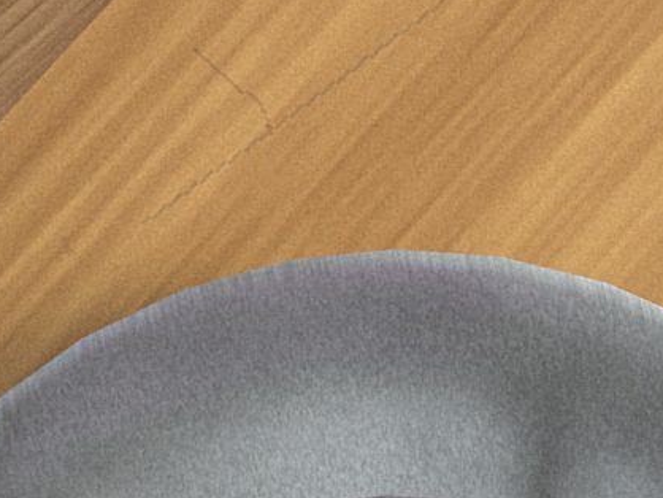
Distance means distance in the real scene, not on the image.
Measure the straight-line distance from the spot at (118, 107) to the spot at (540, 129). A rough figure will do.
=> about 0.08 m
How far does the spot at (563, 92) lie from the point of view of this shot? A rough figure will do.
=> about 0.15 m
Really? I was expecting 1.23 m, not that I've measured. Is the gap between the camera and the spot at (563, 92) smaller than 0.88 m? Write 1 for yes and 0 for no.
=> 1
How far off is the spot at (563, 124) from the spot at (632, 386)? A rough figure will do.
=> about 0.05 m
